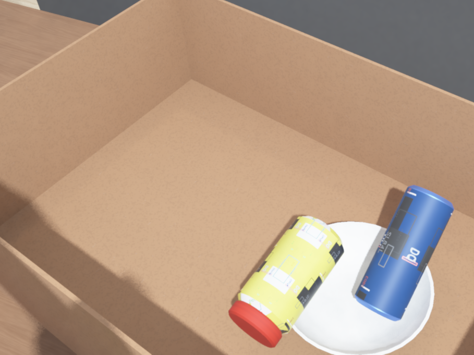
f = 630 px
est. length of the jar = 0.13 m.
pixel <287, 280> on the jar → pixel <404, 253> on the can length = 0.12 m.
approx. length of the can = 0.13 m.
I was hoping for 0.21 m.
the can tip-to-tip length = 0.13 m.
